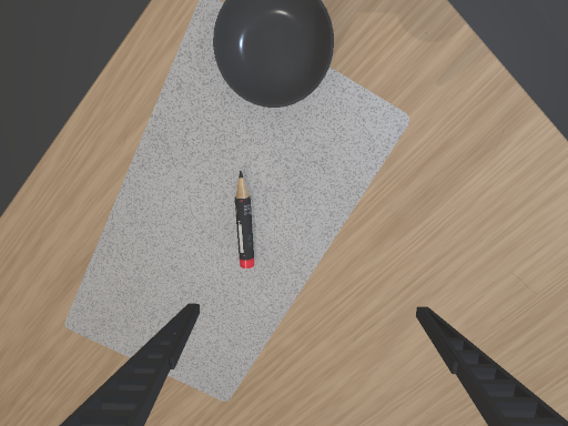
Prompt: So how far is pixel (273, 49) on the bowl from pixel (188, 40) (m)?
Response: 0.093 metres

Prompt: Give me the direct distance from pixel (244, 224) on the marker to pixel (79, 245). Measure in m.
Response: 0.225 metres

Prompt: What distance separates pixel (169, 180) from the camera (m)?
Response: 0.415 metres

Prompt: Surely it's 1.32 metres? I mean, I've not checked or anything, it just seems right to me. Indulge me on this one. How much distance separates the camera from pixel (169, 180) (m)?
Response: 0.415 metres

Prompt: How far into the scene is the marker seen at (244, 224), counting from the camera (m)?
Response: 0.407 metres

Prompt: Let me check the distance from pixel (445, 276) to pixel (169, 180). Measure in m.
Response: 0.366 metres

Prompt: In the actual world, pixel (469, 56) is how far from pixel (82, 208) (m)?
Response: 0.482 metres

